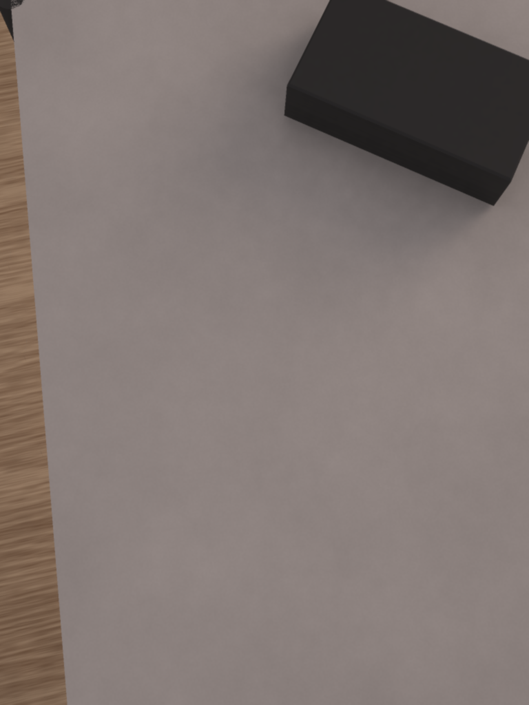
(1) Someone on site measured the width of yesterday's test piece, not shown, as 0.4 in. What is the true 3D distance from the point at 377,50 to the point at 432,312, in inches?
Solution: 3.7
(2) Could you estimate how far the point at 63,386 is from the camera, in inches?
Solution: 12
